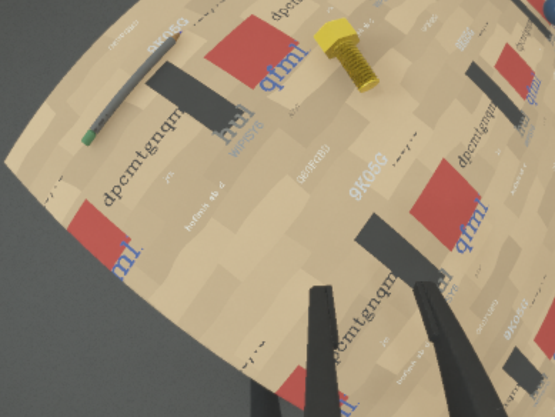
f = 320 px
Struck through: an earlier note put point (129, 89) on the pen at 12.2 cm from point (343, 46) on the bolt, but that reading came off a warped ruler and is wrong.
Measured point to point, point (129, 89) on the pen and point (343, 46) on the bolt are 13.8 cm apart.
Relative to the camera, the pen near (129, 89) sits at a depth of 18.2 cm.
